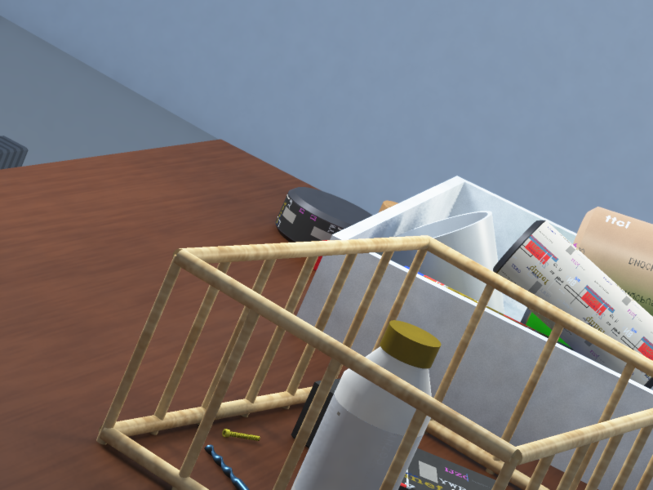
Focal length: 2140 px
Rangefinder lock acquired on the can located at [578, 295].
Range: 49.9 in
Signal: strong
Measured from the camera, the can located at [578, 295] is 49.9 in away.
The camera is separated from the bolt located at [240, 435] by 42.4 in.
